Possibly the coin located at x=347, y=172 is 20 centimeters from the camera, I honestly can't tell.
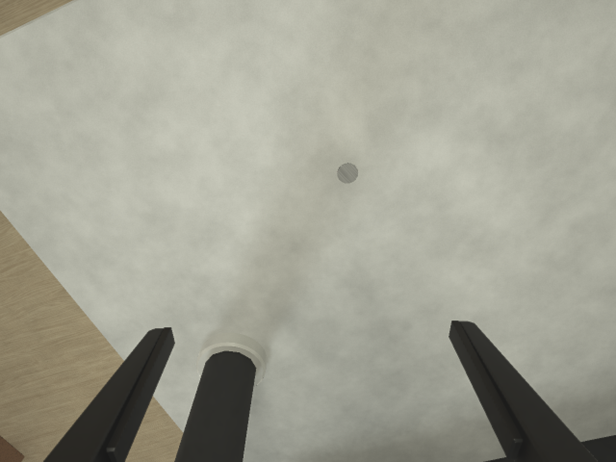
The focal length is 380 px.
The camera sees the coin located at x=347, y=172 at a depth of 39 centimeters.
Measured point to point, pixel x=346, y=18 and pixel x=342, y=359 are 40 centimeters apart.
